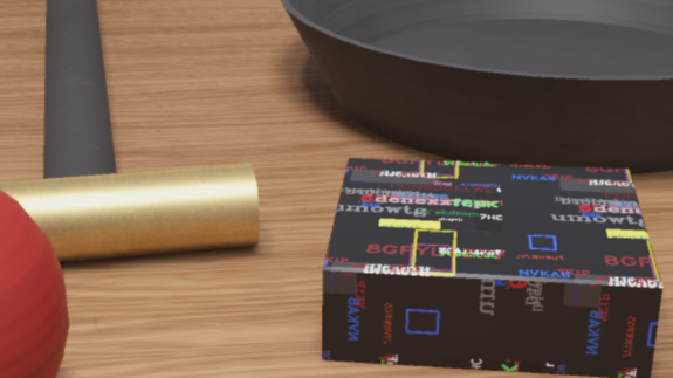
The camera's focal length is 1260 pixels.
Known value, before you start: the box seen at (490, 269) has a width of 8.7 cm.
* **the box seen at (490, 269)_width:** 8.7 cm
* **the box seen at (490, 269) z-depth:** 33 cm
